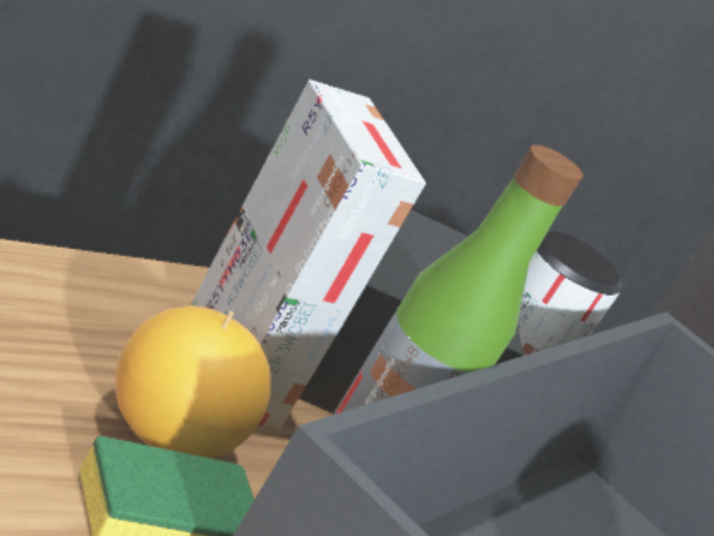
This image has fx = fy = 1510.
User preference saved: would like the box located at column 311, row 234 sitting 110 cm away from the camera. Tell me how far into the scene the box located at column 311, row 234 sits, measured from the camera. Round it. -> 82 cm
